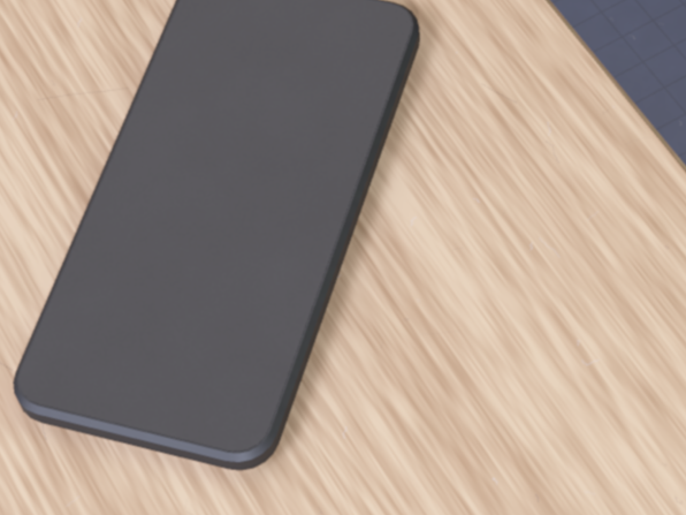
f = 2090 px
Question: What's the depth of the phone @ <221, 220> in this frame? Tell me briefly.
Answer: Maybe 542 mm.

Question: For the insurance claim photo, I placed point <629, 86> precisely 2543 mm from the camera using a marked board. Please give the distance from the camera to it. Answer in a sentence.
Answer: The camera is 2543 mm from point <629, 86>.

